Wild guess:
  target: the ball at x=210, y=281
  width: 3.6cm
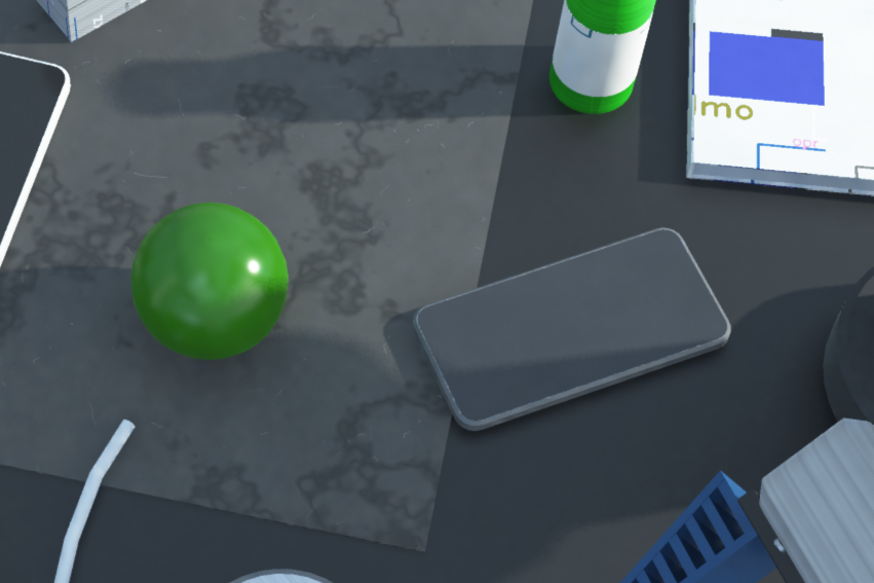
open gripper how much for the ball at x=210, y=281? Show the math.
Depth ≈ 101.9 cm
Opposite edges: (140, 246), (279, 316)
Size in pixels = √((279 − 140)² + (316 − 246)²) = 156 px
Focal length ≈ 2220 px
Actual size = depth × size in pixels / focal length = 101.9 × 156 / 2220 = 7.2 cm
